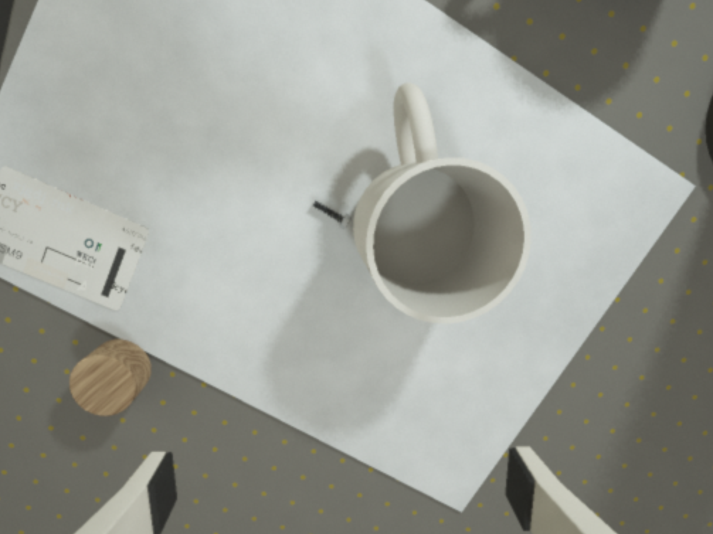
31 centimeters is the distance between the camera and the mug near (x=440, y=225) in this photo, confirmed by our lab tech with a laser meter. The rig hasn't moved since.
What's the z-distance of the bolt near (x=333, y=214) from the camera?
30 centimeters.
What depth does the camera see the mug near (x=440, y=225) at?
31 centimeters.
